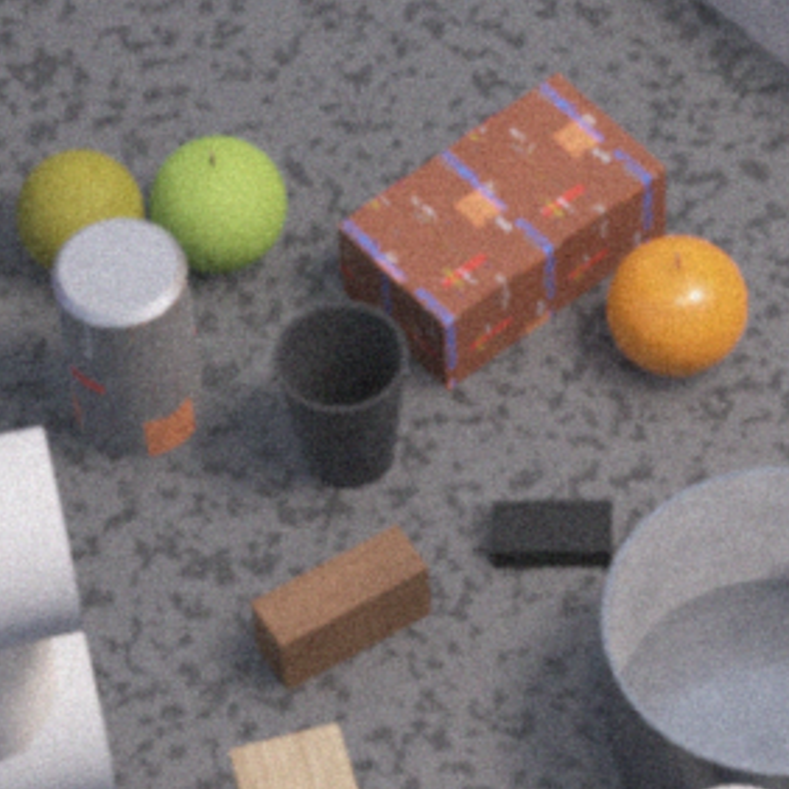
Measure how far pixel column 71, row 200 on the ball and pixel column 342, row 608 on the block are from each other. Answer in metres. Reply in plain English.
Between pixel column 71, row 200 on the ball and pixel column 342, row 608 on the block, the distance is 0.28 m.
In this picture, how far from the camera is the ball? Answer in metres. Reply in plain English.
Seen from the camera, the ball lies at a depth of 2.22 m.
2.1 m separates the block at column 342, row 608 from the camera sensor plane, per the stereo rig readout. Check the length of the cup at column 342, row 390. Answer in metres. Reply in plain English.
Along its longest axis, the cup at column 342, row 390 measures 0.09 m.
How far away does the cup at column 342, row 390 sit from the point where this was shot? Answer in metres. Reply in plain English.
In camera coordinates, the cup at column 342, row 390 has a depth of 2.19 m.
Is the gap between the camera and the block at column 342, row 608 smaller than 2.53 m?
yes
